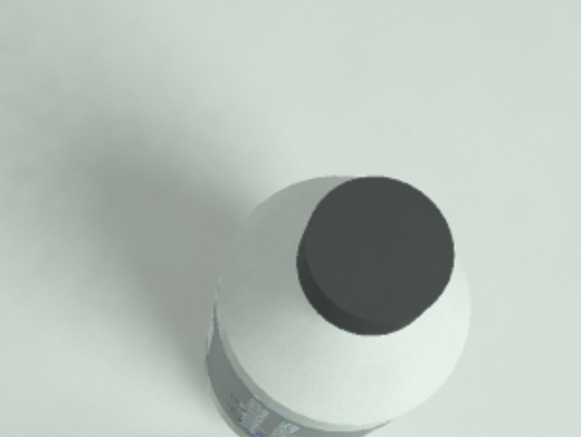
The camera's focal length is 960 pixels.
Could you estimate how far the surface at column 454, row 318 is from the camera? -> 21.8cm.
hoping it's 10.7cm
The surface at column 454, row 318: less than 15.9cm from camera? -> No.
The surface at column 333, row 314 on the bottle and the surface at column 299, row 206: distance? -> 3.5cm.
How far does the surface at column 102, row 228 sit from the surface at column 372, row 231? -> 14.4cm.
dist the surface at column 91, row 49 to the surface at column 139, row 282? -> 8.6cm.
